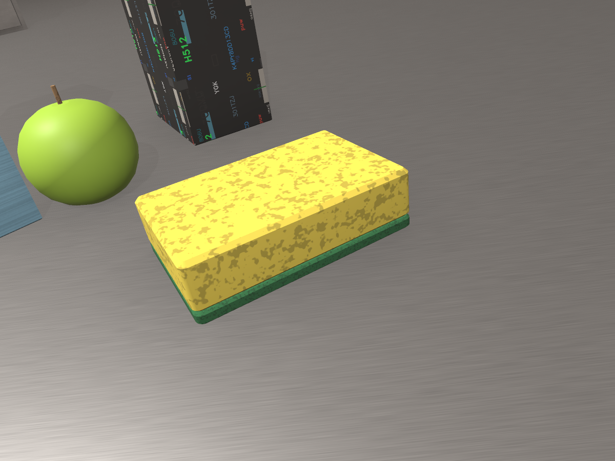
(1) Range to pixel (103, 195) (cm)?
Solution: 27.8 centimetres
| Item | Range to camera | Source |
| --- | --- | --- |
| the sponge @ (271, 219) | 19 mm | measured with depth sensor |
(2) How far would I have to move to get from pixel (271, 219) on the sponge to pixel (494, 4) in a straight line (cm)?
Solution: 59 centimetres
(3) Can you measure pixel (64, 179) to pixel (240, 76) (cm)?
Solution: 14.7 centimetres
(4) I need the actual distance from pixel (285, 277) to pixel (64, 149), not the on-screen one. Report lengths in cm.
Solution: 14.6 centimetres
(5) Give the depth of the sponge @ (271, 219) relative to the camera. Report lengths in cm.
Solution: 19 mm can't be right. It looks like about 19 centimetres.
